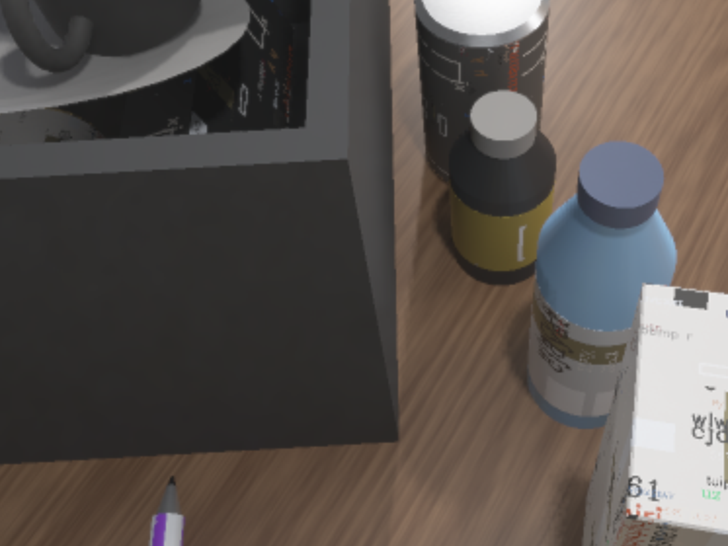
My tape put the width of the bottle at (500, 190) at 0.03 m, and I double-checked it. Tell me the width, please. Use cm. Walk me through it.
Real size ≈ 3.0 cm (given)
There's nothing to calculate: the width is 3.0 cm.
